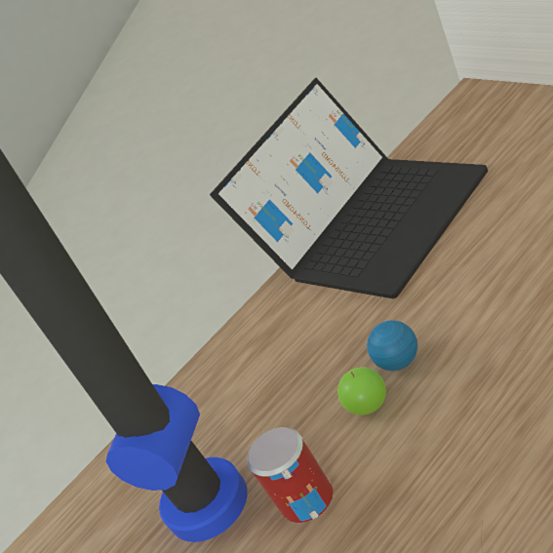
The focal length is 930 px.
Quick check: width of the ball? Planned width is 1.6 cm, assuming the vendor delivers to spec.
roughly 6.7 cm

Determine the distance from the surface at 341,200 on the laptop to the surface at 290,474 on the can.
About 63.7 cm apart.

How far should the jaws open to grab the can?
7.1 cm

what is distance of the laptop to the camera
The camera is 158.4 cm from the laptop.

